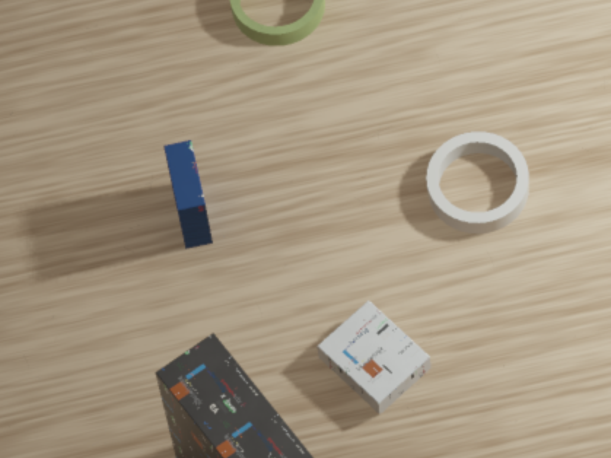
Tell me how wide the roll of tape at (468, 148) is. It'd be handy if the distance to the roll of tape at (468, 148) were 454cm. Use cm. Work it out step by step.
Distance ≈ 346.4 cm
Edges: (427, 182), (528, 182)
Span in the image = 528 - 427 = 101 px
Focal length ≈ 3620 px
True span = distance * span in the image / focal length = 346.4 * 101 / 3620 = 9.7 cm
